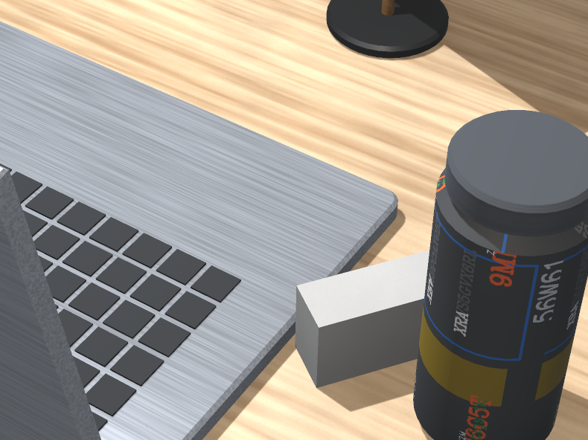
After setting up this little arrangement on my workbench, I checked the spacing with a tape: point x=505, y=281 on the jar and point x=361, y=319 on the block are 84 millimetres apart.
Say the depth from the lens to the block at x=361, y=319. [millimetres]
500 millimetres
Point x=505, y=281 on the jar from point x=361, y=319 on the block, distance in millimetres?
84 millimetres
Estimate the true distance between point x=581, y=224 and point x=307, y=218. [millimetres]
162 millimetres
